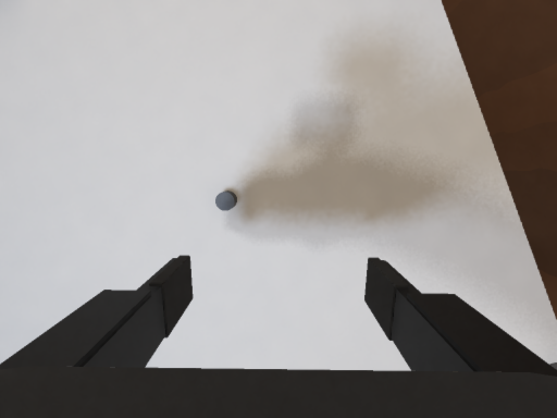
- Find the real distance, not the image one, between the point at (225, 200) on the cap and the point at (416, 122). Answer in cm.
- 18.8 cm
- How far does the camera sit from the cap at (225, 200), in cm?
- 21.4 cm
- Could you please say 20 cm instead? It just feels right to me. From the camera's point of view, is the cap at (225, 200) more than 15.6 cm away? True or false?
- true
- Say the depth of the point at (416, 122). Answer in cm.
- 21.4 cm
